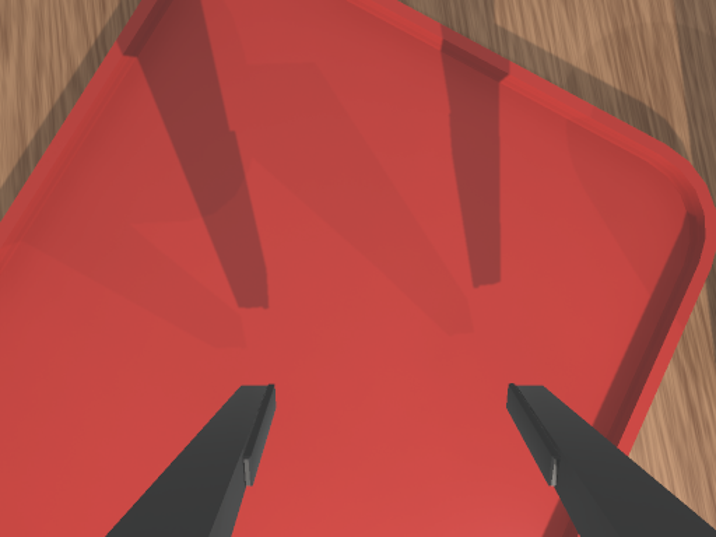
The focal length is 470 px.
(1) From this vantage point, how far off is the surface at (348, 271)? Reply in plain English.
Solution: The depth of the surface at (348, 271) is 0.163 metres.
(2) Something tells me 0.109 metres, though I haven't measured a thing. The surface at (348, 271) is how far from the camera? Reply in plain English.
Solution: The distance between the lens and the surface at (348, 271) is 0.163 metres.
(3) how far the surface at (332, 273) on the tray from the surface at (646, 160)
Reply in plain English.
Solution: The direct distance between the surface at (332, 273) on the tray and the surface at (646, 160) works out to 0.123 metres.
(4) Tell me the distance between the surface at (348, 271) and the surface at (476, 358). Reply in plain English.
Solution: A straight line from the surface at (348, 271) to the surface at (476, 358) would be 0.053 metres long.
